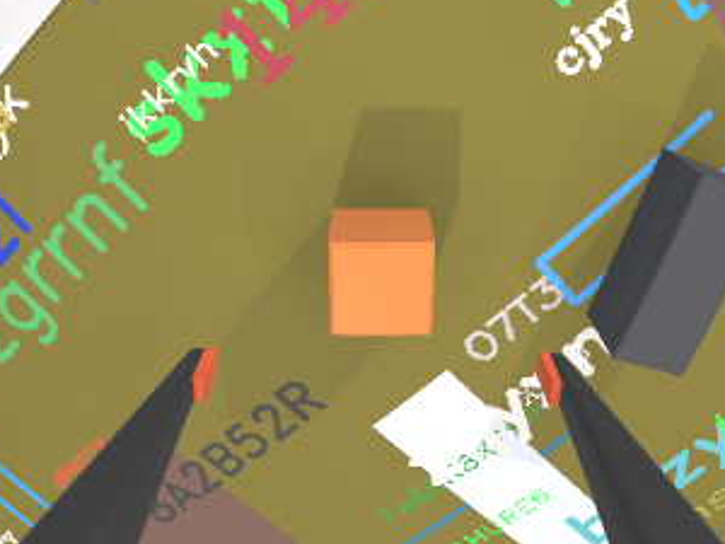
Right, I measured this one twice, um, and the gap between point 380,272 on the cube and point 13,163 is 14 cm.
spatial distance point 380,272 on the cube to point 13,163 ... 14 cm
